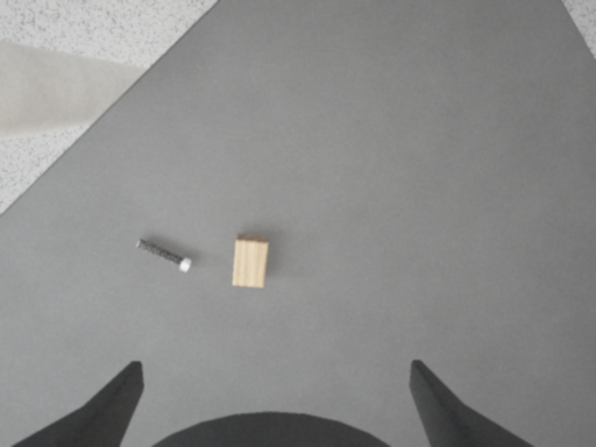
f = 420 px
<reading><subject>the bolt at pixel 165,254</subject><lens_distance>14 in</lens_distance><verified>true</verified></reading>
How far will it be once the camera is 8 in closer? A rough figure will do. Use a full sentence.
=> It works out to 6 in.
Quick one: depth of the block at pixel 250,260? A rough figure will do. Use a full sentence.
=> Seen from the camera, the block at pixel 250,260 lies at a depth of 14 in.
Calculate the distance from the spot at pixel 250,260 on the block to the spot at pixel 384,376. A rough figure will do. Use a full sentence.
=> The segment joining the spot at pixel 250,260 on the block and the spot at pixel 384,376 has a length of 7 in.
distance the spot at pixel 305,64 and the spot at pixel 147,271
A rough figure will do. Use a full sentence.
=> Going straight from the spot at pixel 305,64 to the spot at pixel 147,271 covers 9 in.
